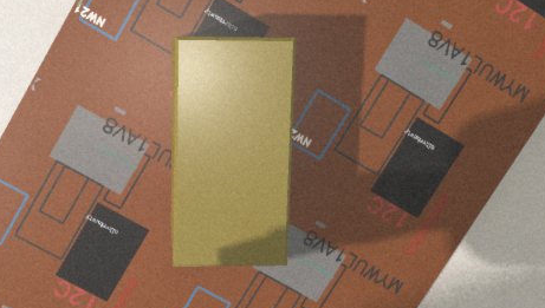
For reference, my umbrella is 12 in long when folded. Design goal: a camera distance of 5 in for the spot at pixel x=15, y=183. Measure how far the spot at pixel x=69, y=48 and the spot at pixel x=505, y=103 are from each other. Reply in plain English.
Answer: Around 5 in.
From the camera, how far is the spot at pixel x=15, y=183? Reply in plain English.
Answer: About 7 in.
